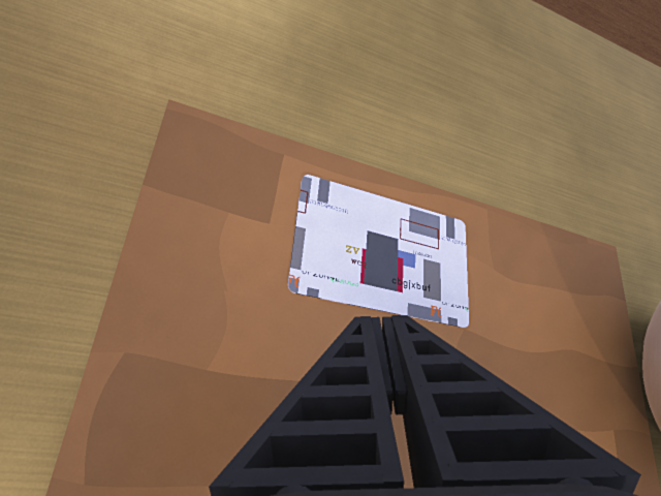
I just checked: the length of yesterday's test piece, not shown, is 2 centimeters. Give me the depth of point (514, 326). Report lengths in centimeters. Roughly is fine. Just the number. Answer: 21
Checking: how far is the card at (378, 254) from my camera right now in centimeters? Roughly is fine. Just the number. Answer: 19
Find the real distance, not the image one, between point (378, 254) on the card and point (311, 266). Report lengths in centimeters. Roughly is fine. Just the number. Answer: 3
